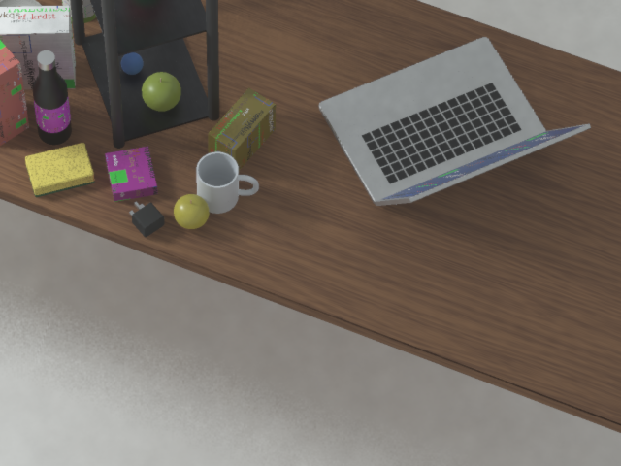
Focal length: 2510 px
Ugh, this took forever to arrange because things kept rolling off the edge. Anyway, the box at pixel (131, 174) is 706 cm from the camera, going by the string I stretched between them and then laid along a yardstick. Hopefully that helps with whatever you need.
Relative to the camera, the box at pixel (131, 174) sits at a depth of 706 cm.
